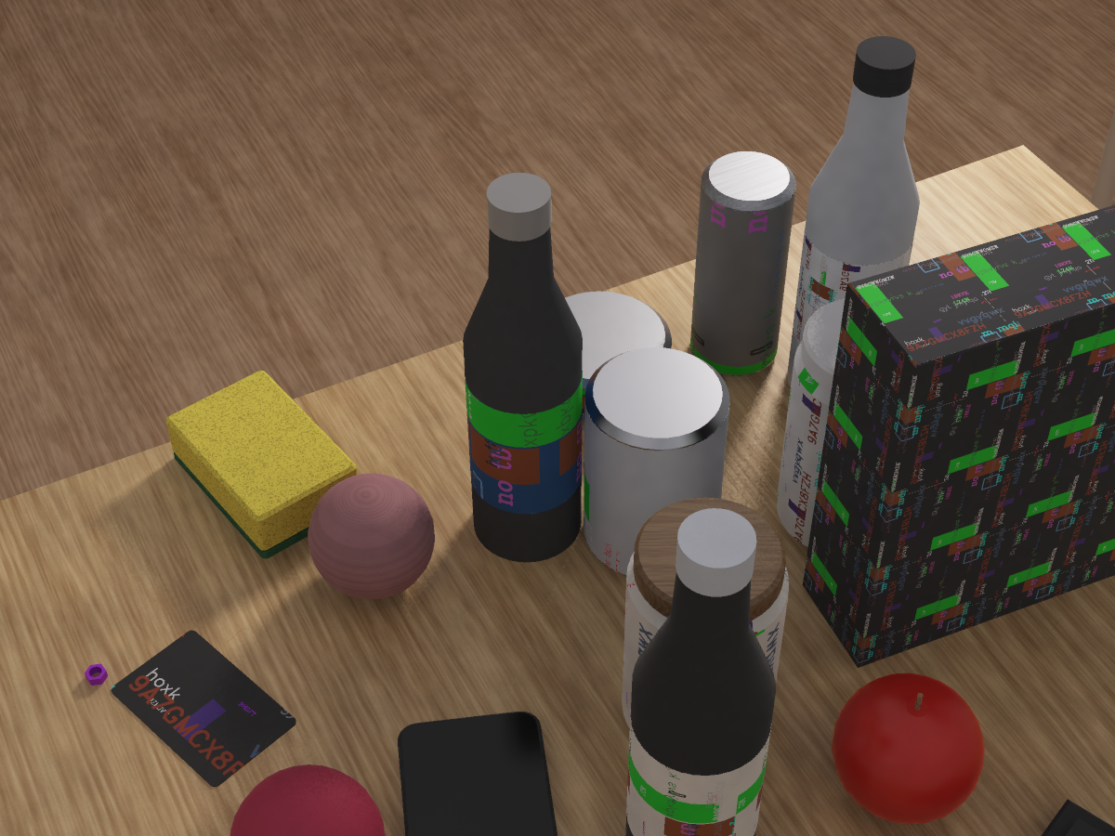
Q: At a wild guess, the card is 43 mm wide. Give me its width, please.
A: Around 54 mm, I'd say.
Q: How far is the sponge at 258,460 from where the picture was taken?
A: It's about 967 mm away.
